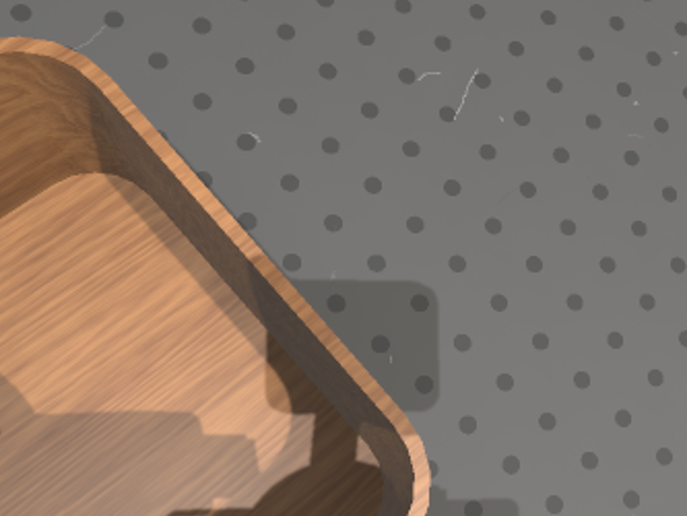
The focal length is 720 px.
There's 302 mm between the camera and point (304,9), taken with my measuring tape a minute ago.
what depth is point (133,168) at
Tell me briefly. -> Depth: 252 mm.
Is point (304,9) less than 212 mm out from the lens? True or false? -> false
